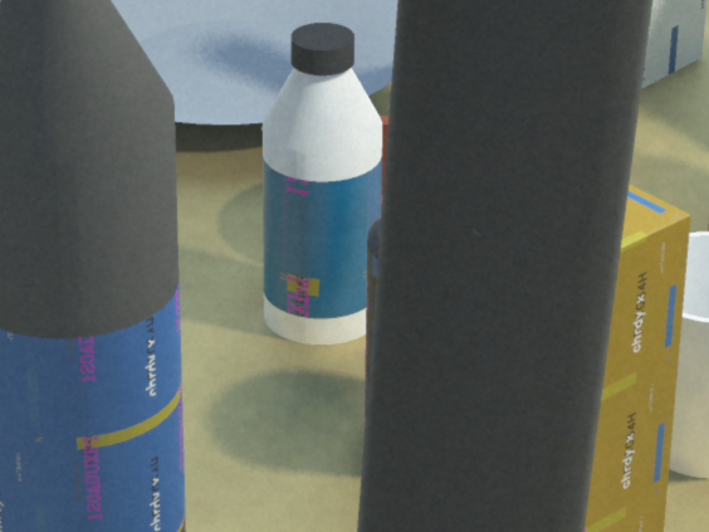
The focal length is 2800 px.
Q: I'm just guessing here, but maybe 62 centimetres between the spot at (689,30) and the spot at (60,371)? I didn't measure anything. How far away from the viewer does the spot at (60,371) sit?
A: Approximately 108.1 centimetres.
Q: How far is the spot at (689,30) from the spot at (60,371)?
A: Approximately 64 centimetres.
